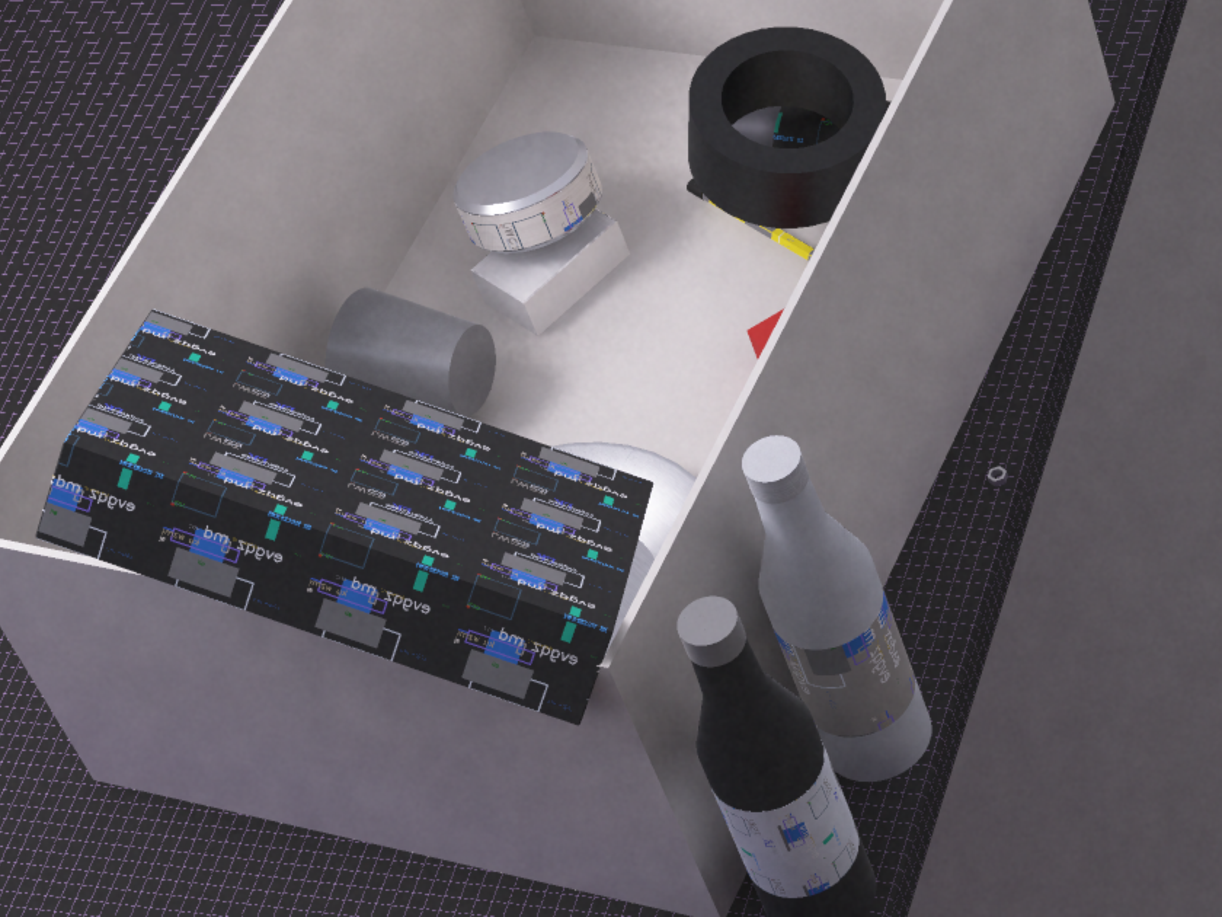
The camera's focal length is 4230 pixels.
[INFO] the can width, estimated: 8cm
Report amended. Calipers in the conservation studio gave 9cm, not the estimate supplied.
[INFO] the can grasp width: 9cm
